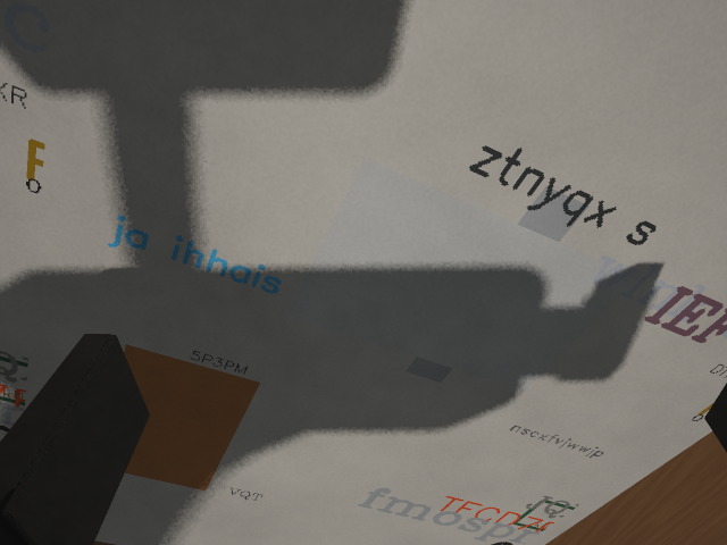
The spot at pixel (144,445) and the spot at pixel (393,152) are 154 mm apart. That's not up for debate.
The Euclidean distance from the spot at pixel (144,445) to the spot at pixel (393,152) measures 154 mm.
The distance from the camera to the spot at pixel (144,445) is 195 mm.
